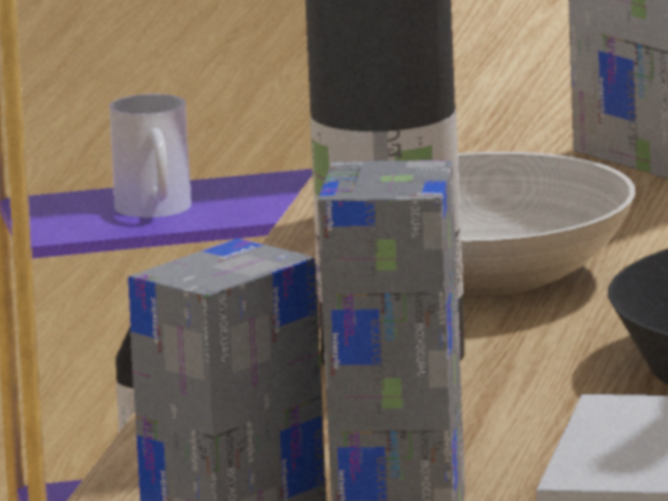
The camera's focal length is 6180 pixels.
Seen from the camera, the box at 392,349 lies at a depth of 3.4 meters.
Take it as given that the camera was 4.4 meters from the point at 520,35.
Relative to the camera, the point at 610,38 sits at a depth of 4.1 meters.
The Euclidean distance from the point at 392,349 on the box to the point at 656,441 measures 0.2 meters.
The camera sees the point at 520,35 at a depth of 4.4 meters.
